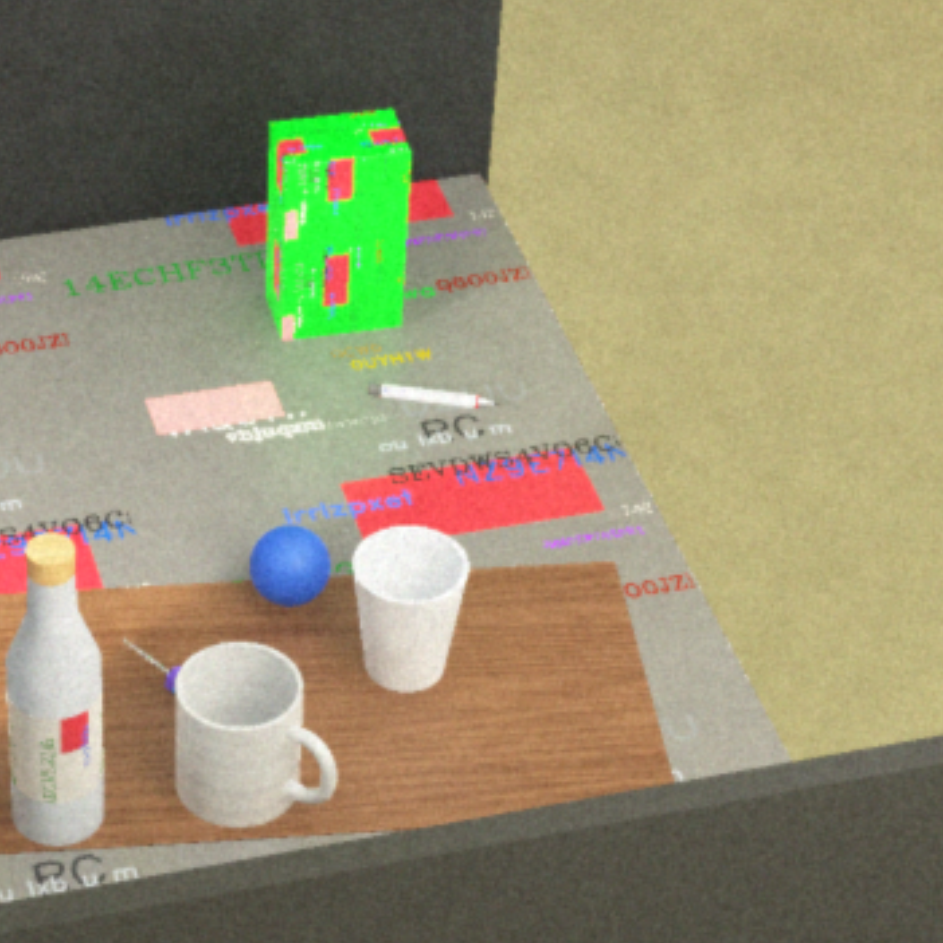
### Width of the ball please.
0.06 metres.

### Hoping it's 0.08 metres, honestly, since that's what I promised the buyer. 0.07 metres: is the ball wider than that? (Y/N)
N.

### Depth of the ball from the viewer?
2.32 metres.

